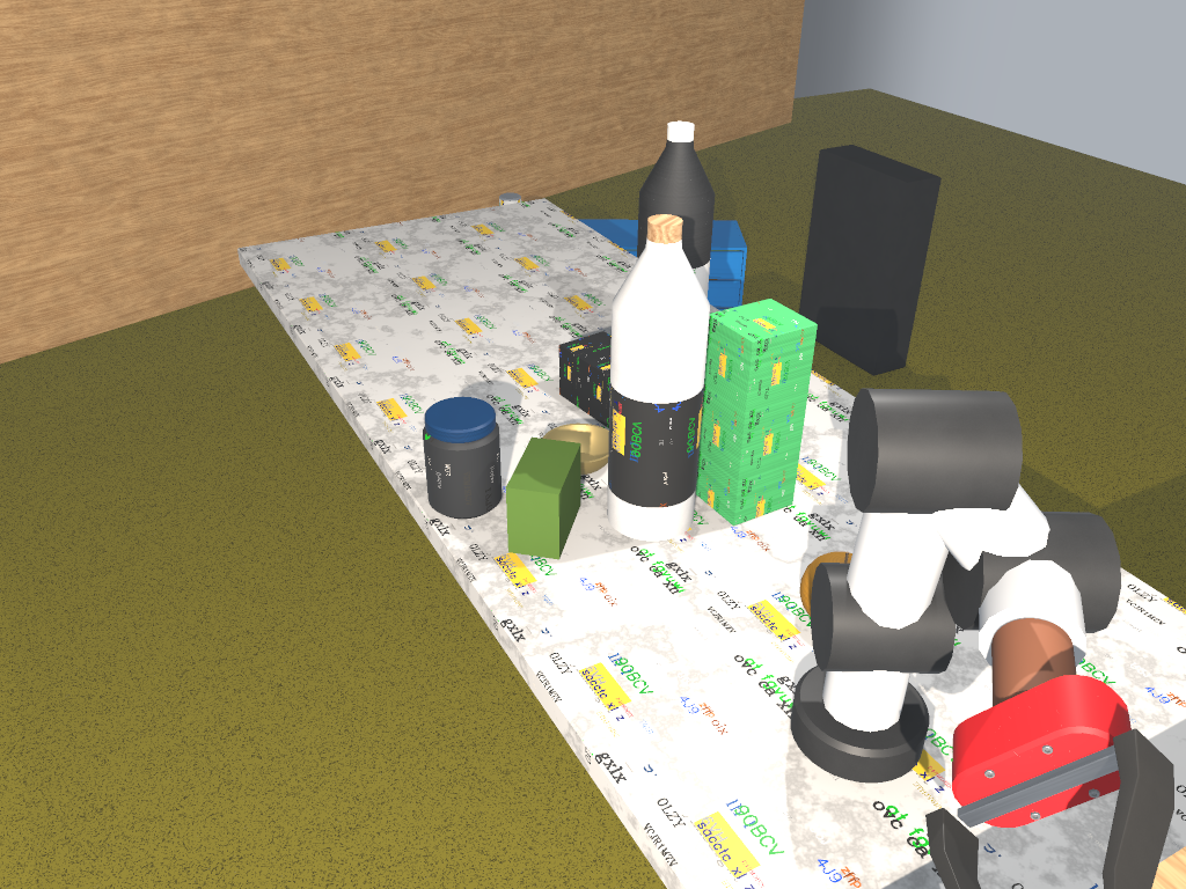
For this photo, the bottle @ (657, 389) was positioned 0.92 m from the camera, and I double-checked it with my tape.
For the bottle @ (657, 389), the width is 0.08 m.
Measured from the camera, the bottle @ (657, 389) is 0.92 m away.
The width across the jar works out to 0.07 m.
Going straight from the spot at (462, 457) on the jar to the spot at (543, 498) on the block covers 0.1 m.
